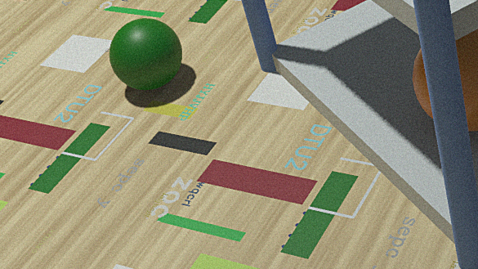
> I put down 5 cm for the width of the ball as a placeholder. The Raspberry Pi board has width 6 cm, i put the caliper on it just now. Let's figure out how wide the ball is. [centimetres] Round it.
6 cm
